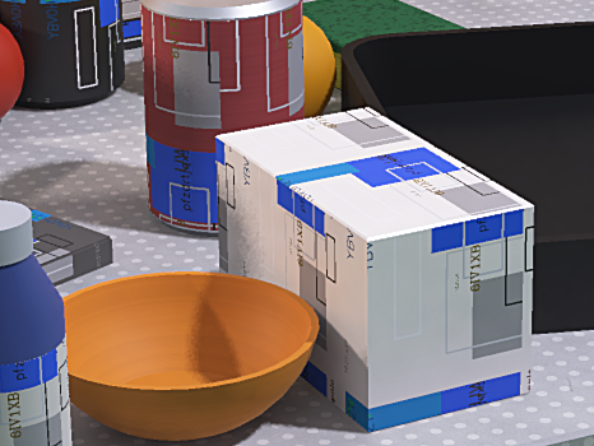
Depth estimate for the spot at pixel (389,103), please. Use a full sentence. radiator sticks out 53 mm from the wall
The camera sees the spot at pixel (389,103) at a depth of 1277 mm.
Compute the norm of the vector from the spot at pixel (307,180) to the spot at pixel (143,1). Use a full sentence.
Taking depth into account, the spot at pixel (307,180) and the spot at pixel (143,1) are 179 mm apart.
